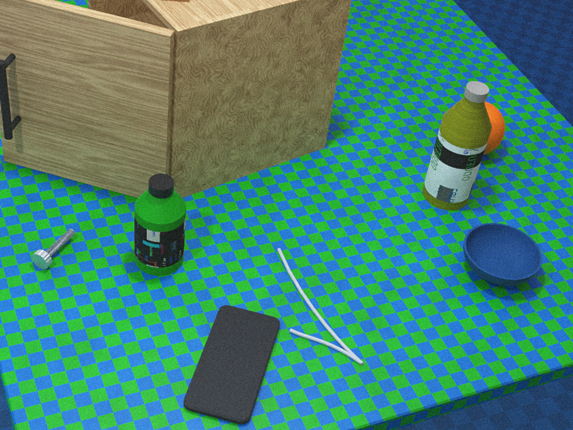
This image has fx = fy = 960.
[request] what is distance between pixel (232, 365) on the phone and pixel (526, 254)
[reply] 43.9 cm
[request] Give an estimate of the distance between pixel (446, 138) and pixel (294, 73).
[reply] 22.1 cm
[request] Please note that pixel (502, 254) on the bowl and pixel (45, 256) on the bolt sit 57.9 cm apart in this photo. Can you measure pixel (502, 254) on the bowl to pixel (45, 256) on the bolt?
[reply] 57.9 cm
